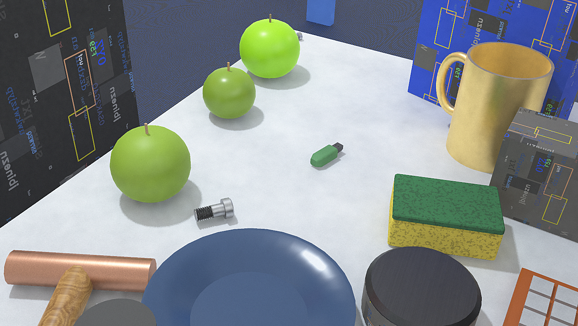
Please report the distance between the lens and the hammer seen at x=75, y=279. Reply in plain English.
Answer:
The hammer seen at x=75, y=279 is at a depth of 432 mm.
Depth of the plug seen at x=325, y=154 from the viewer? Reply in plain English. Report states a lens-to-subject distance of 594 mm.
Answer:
Along the camera's viewing axis, the plug seen at x=325, y=154 is 594 mm out.
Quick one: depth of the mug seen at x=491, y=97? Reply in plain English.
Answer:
In camera coordinates, the mug seen at x=491, y=97 has a depth of 554 mm.
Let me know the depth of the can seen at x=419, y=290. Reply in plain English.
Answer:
Along the camera's viewing axis, the can seen at x=419, y=290 is 422 mm out.
